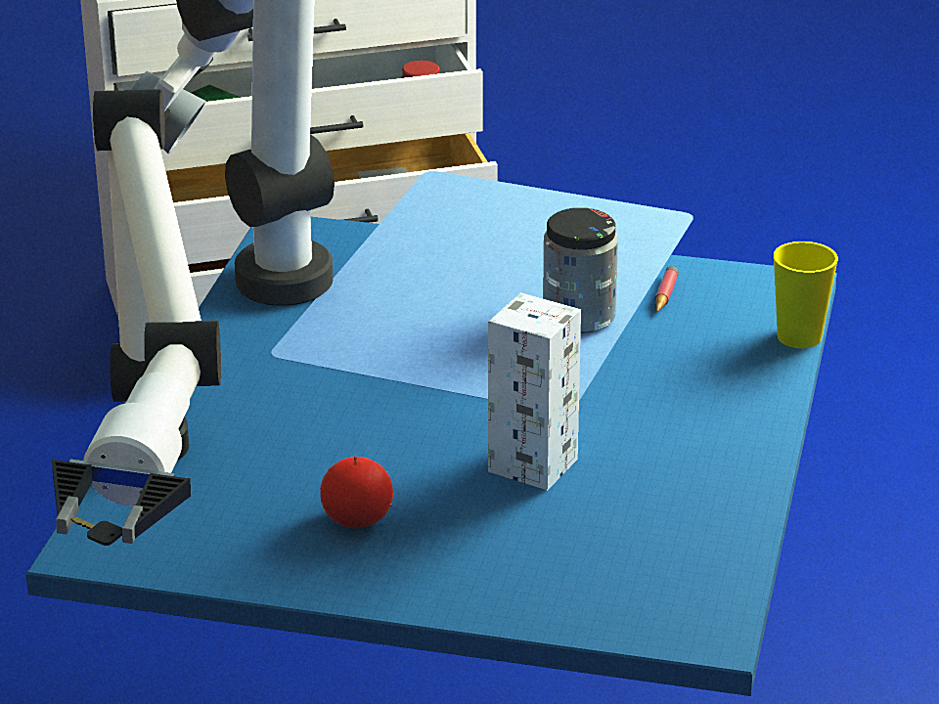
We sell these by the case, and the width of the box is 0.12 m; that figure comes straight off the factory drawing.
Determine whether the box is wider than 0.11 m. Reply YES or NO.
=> YES
